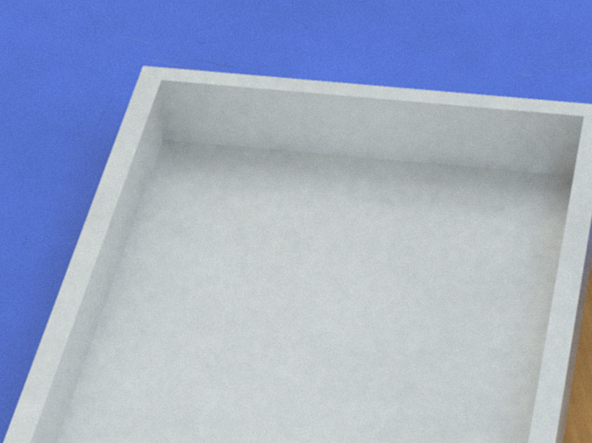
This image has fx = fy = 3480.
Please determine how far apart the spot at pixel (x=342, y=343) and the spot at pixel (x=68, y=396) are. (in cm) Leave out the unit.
9
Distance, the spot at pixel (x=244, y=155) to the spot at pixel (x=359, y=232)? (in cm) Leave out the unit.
6
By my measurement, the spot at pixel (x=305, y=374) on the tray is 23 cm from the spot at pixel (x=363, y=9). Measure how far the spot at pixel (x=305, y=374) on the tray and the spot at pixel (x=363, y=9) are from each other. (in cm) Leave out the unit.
23
